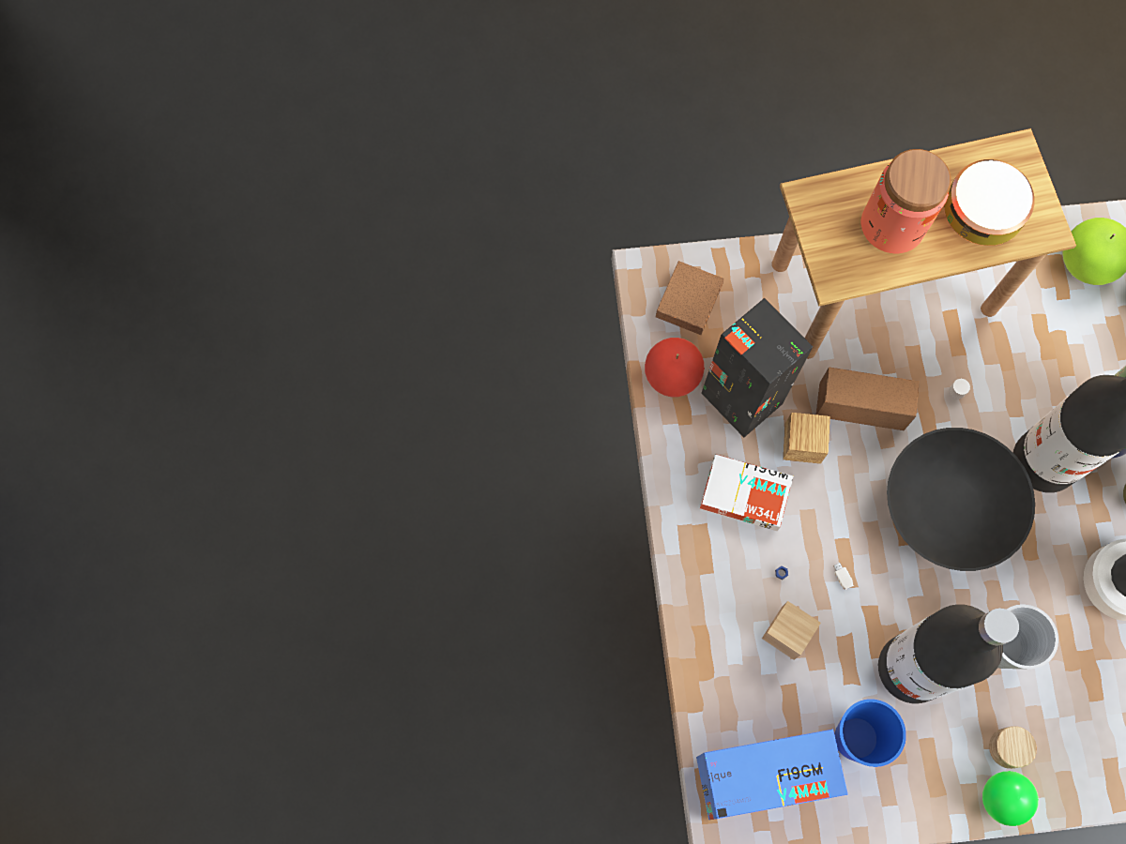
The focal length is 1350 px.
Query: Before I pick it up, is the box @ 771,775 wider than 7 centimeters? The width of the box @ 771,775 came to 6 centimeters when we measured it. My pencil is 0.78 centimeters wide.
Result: no
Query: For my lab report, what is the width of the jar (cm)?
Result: 6 centimeters
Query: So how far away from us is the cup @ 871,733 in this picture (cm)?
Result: 136 centimeters
